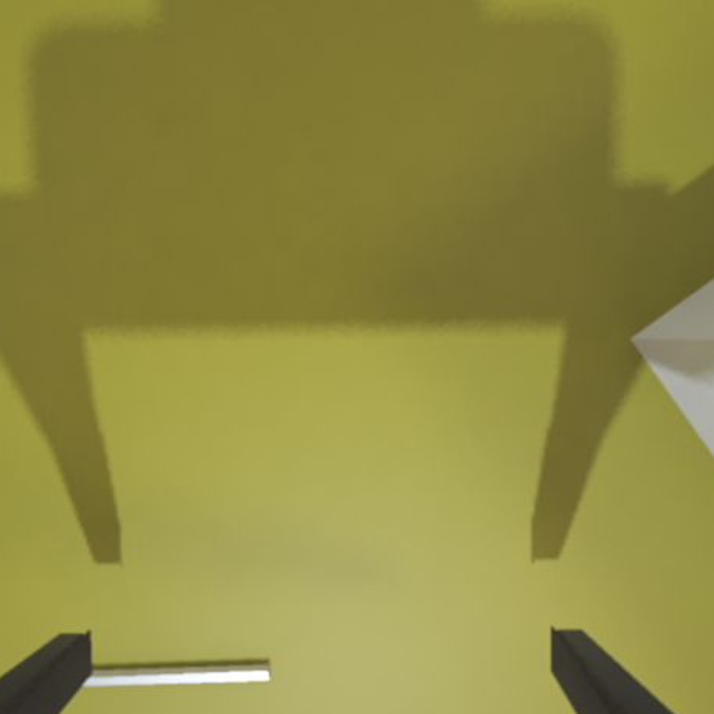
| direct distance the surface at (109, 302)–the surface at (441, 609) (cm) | 12.3 |
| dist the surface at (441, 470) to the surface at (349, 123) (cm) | 9.5 |
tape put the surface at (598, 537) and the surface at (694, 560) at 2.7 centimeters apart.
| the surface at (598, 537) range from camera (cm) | 18.5 |
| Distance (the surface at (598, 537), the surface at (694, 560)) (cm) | 2.7 |
